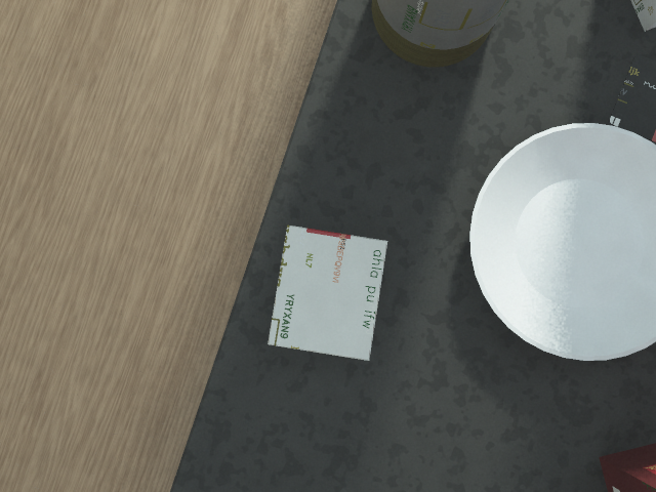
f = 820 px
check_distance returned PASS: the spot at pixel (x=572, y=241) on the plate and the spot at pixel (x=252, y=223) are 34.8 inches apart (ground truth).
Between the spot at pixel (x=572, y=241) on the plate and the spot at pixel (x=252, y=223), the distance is 34.8 inches.
